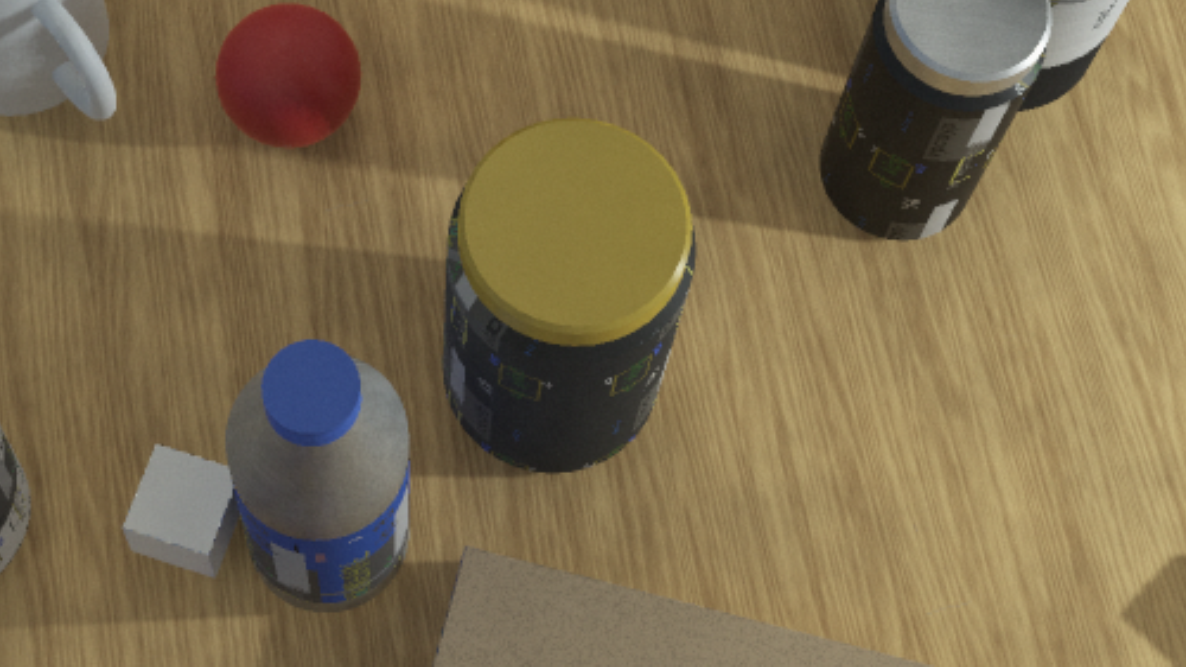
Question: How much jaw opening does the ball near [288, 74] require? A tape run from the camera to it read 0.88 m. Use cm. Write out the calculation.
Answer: Distance ≈ 88.0 cm (your figure)
Endpoints: (217, 74), (359, 74)
Apparent size = 359 − 217 = 142 px
Focal length ≈ 2280 px
Actual size = distance × apparent size ÷ focal length = 88.0 × 142 ÷ 2280 = 5.5 cm
